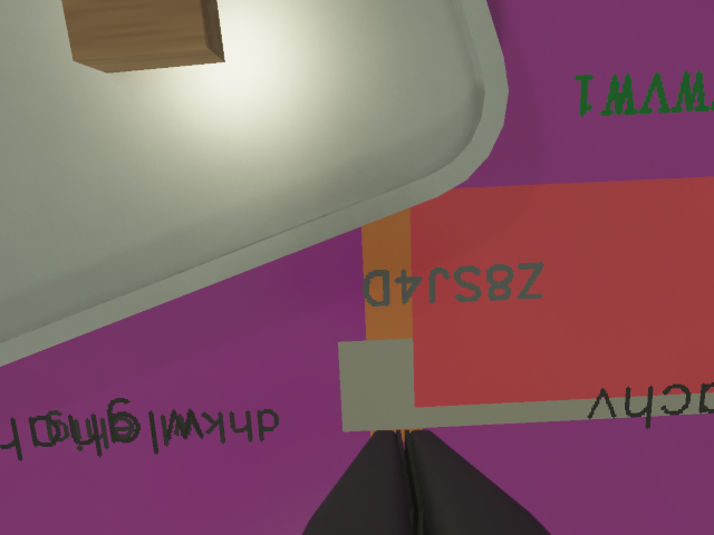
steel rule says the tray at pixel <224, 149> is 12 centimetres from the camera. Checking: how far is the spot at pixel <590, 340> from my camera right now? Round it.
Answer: approximately 13 centimetres
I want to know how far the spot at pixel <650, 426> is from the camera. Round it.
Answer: approximately 14 centimetres
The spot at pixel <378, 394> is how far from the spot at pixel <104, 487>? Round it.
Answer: approximately 8 centimetres
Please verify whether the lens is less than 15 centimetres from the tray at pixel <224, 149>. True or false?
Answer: true
